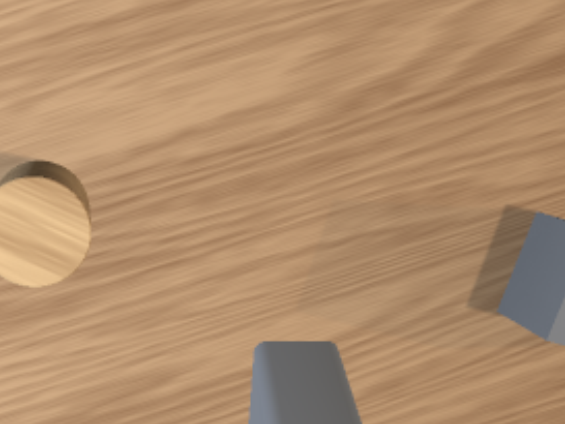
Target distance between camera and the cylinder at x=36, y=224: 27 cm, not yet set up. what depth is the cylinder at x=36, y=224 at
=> about 25 cm
